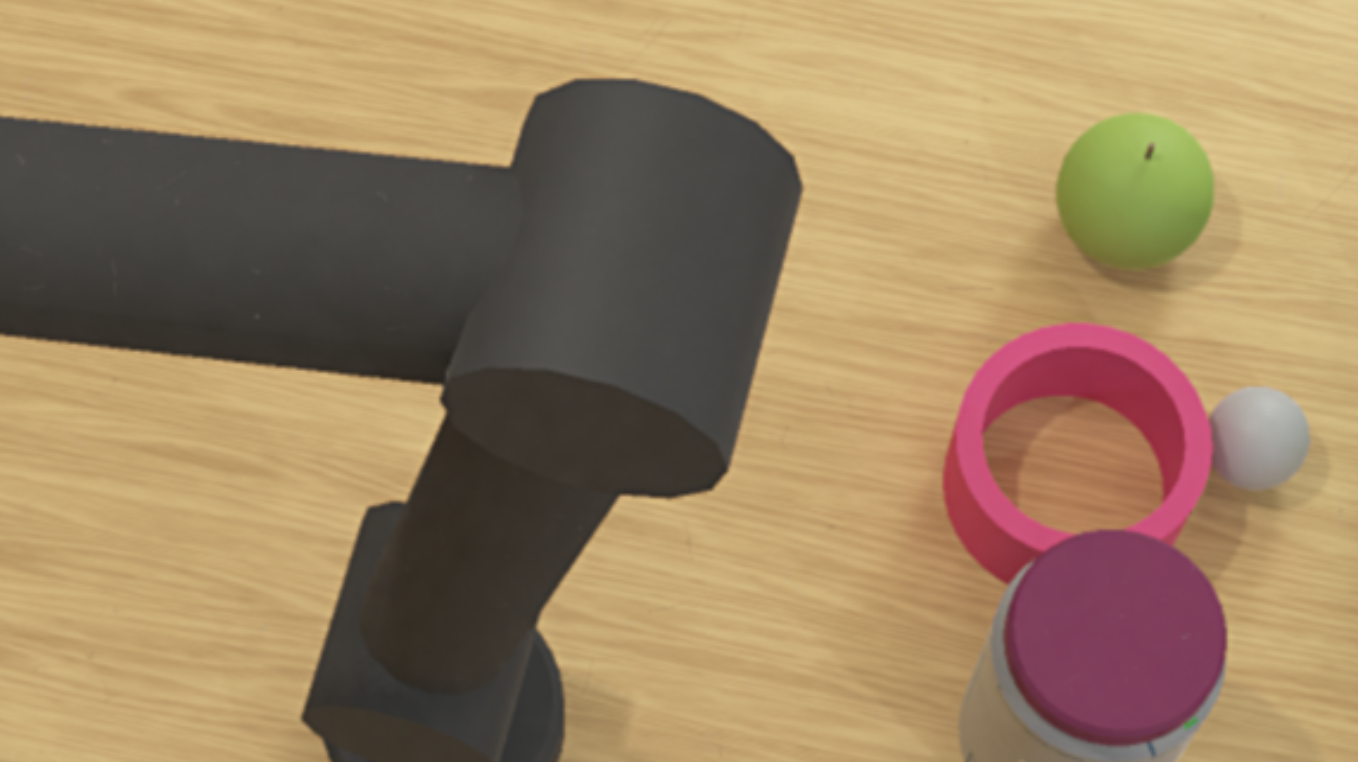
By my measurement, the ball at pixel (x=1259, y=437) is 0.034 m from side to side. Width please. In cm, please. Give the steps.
Physical span = 3.4 cm (your figure)
Answer: 3.4 cm
